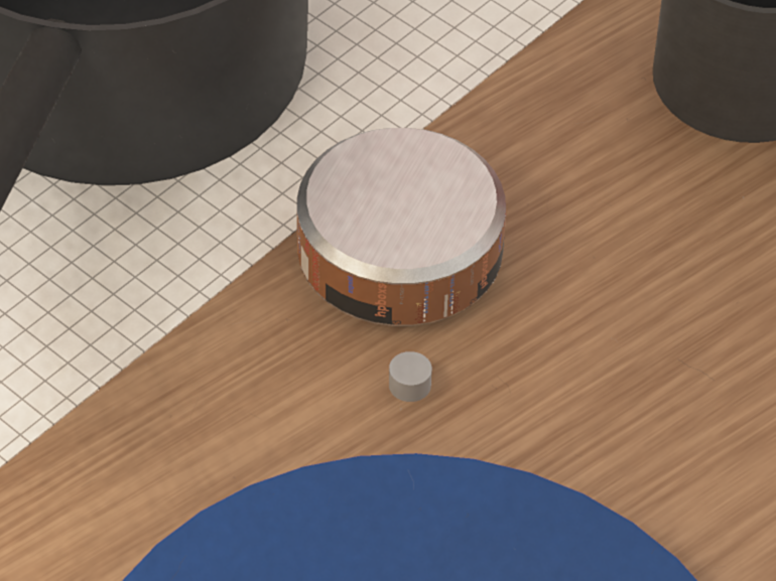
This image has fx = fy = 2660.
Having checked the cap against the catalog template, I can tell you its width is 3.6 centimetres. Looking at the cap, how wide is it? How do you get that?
True size ≈ 3.6 cm (from the question)
There's nothing to calculate: the width is 3.6 cm.
